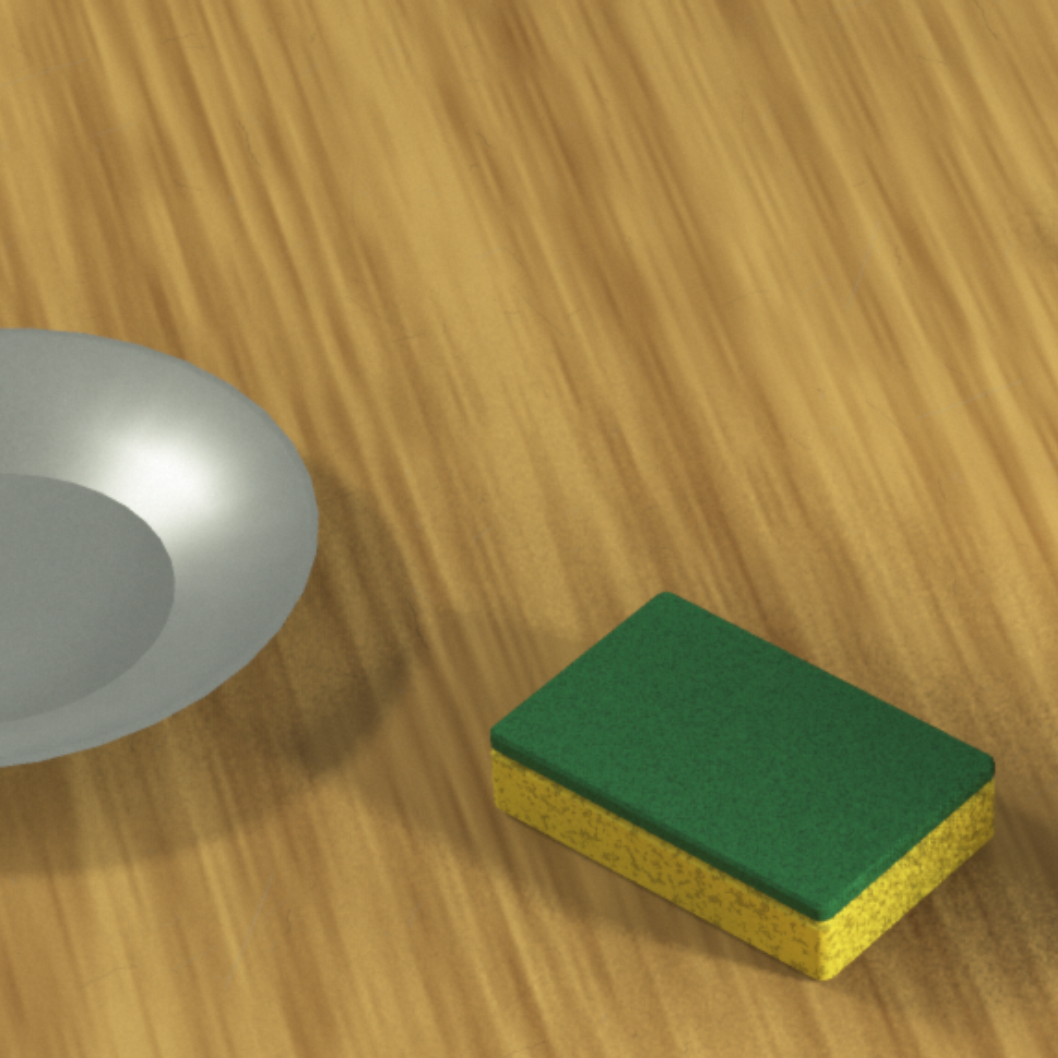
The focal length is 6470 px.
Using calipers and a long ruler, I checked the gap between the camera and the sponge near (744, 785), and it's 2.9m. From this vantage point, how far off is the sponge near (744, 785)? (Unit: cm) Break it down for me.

Depth = 290.0 cm, as given
So the depth is 290.0 cm.
